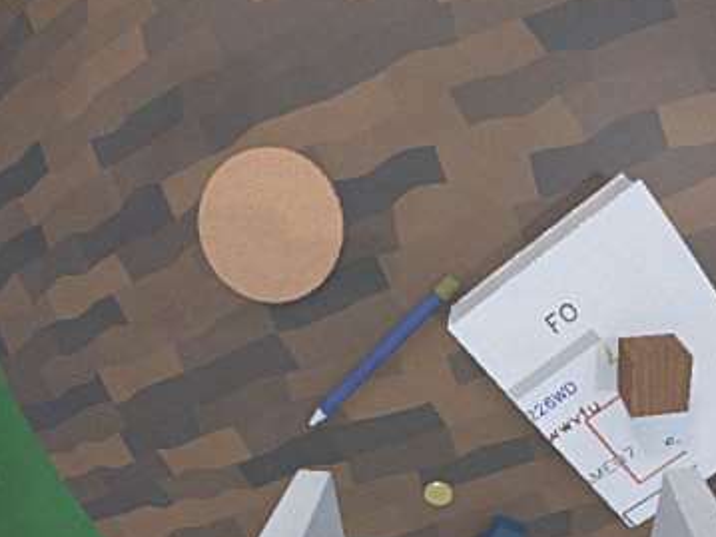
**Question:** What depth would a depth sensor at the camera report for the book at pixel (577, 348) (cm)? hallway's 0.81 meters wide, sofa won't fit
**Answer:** Approximately 25.5 cm

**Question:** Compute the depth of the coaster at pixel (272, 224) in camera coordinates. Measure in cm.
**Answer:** Approximately 30.5 cm

